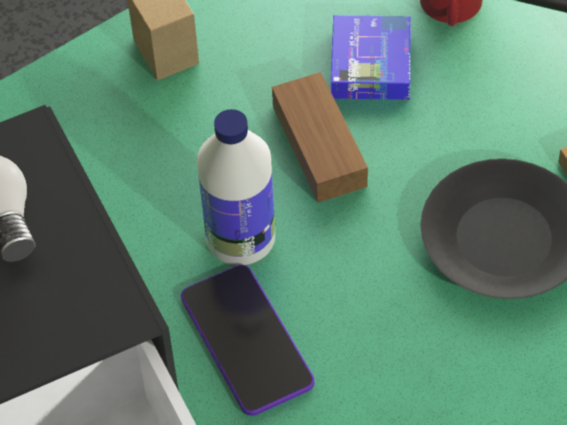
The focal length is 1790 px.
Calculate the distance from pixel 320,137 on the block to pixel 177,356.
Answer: 0.27 metres
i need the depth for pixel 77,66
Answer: 1.87 metres
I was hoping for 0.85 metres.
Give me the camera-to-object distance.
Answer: 1.87 metres
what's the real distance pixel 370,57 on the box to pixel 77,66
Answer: 0.31 metres
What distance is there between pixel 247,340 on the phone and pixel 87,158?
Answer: 0.27 metres
